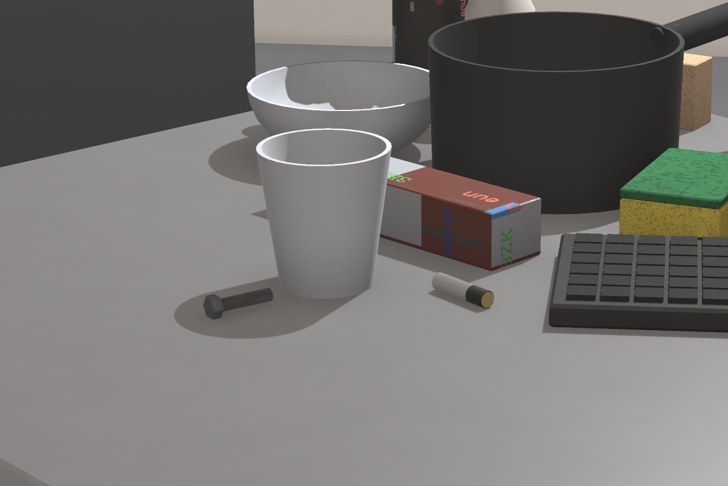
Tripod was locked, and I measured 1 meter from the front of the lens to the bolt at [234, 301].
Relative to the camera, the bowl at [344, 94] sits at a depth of 1.26 meters.
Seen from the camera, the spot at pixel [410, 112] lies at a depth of 1.18 meters.
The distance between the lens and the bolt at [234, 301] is 1 meter.
